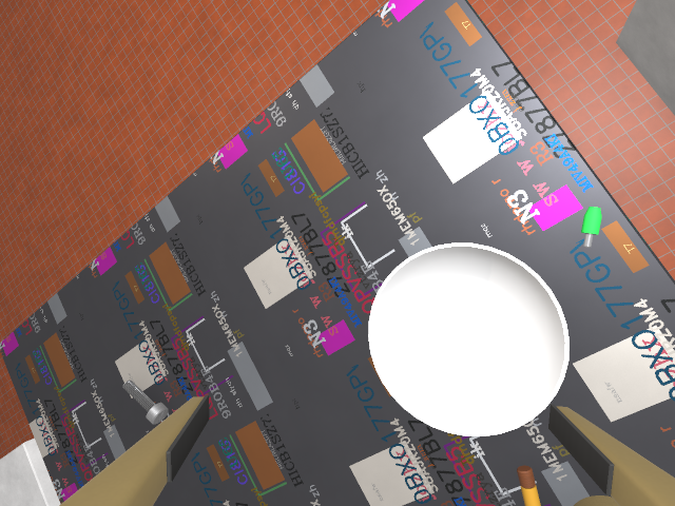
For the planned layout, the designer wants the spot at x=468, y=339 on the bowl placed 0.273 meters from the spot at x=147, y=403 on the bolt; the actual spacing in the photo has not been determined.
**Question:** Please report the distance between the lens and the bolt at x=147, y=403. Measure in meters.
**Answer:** 0.511 meters

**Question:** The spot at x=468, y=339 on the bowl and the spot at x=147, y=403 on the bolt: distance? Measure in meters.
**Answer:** 0.376 meters

